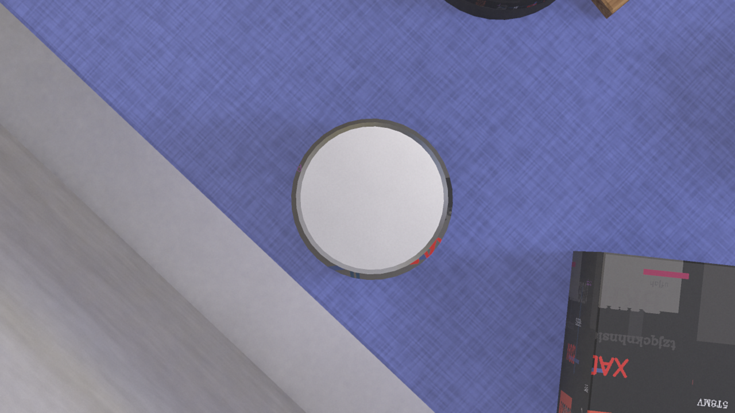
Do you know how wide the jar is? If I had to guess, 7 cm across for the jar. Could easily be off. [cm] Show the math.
Depth ≈ 80.9 cm
Opposite edges: (291, 199), (452, 199)
Span in the image = 452 − 291 = 161 px
Focal length ≈ 1830 px
True span = depth × span in the image ÷ focal length = 80.9 × 161 ÷ 1830 = 7.1 cm
